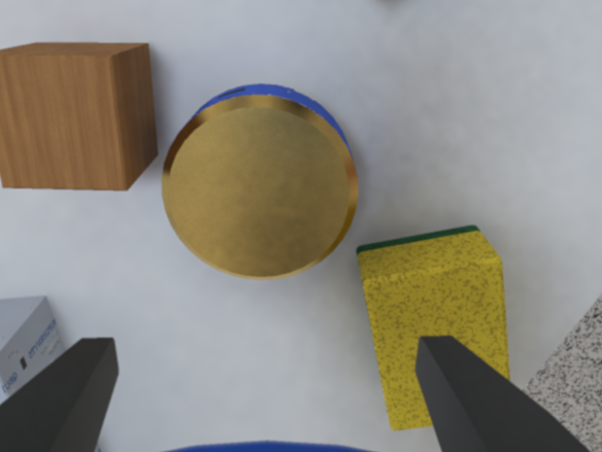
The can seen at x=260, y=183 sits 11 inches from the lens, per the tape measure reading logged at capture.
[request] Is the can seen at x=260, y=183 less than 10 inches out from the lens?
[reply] nope
